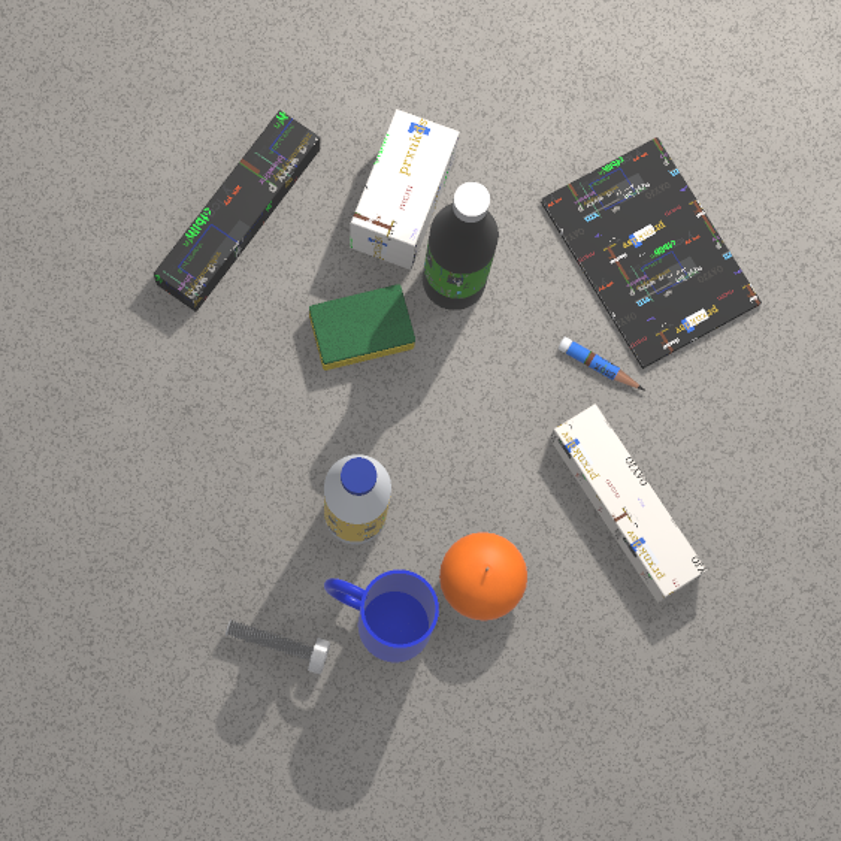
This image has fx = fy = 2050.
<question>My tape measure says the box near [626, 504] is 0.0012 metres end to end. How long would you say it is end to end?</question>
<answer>It looks closer to 0.18 metres, so I'd double-check that 0.0012 metres.</answer>
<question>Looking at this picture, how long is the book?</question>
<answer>0.19 metres</answer>
